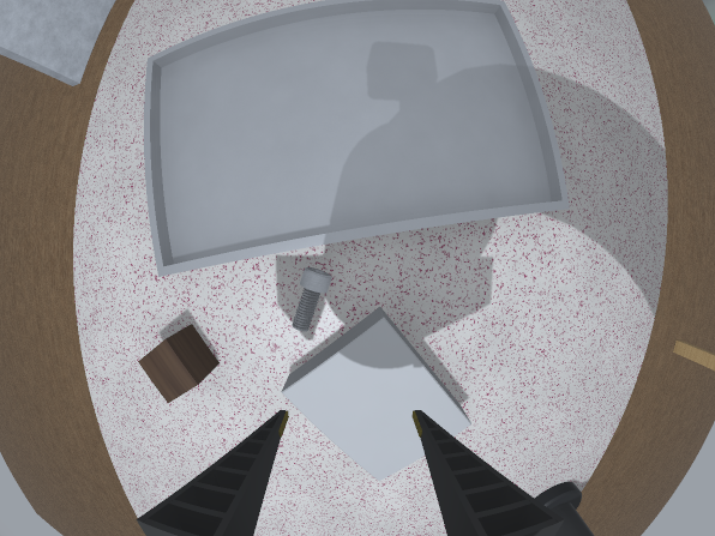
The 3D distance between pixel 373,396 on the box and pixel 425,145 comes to 16.8 centimeters.
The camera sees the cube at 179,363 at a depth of 16.6 centimeters.
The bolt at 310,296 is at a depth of 18.6 centimeters.
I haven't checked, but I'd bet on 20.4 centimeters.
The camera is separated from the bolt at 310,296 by 18.6 centimeters.
